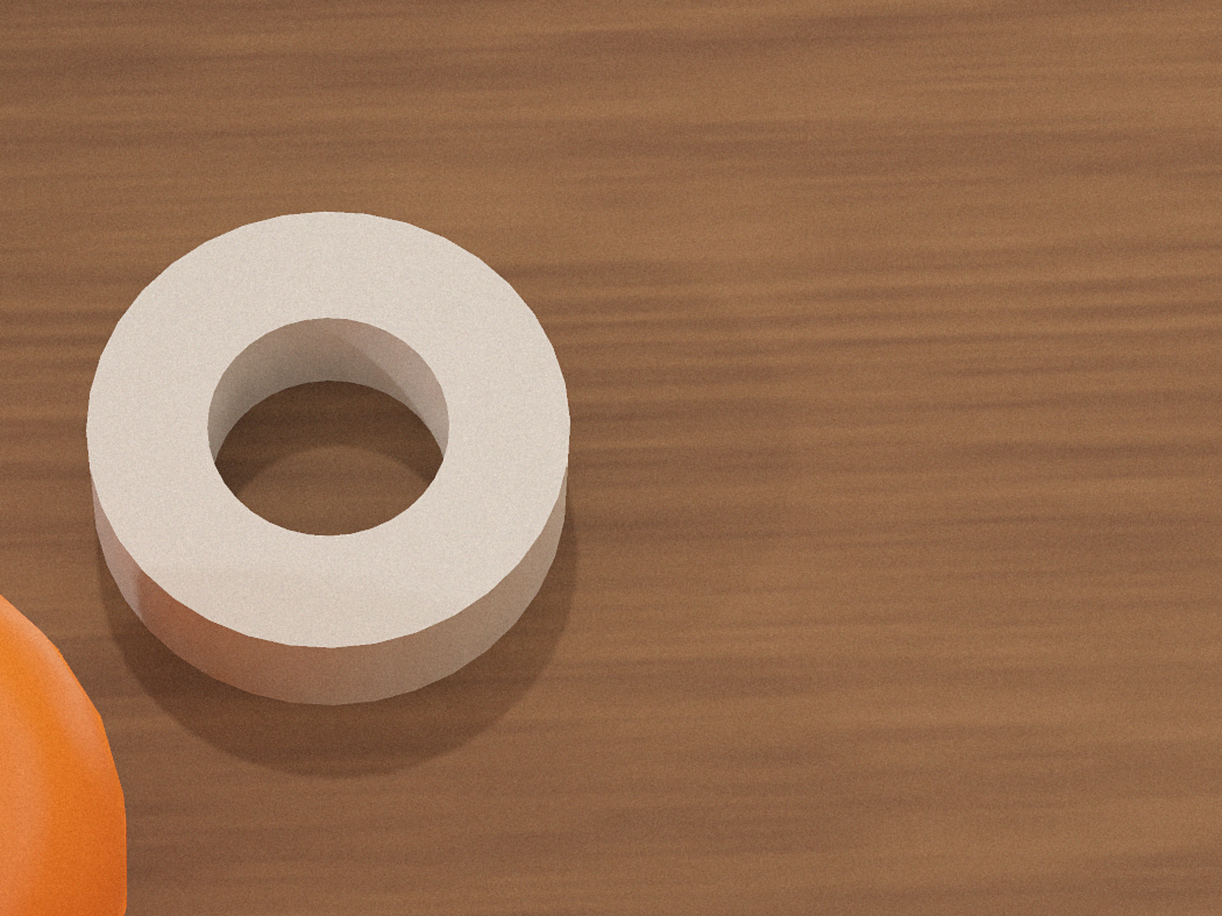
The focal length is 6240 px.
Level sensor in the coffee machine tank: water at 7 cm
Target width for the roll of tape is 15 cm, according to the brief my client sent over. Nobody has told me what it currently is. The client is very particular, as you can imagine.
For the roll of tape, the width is 6 cm.
